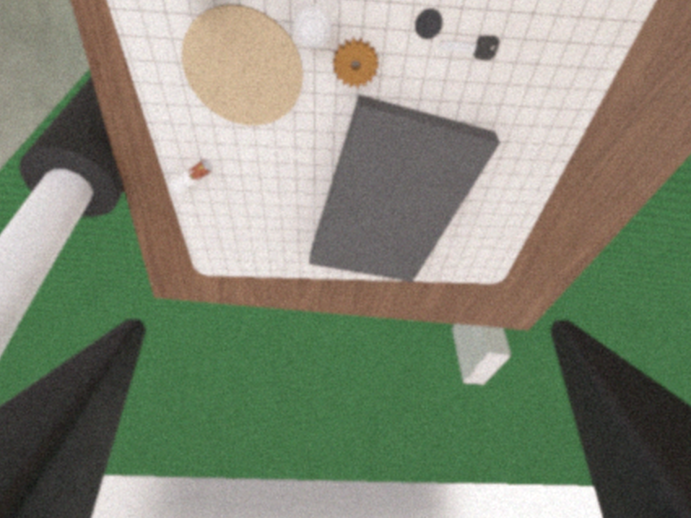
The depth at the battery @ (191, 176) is 44 centimetres.
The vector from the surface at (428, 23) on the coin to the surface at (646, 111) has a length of 24 centimetres.
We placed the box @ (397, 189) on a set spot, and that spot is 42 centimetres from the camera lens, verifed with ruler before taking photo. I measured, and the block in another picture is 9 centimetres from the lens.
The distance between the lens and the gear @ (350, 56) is 34 centimetres.
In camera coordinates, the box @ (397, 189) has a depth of 42 centimetres.
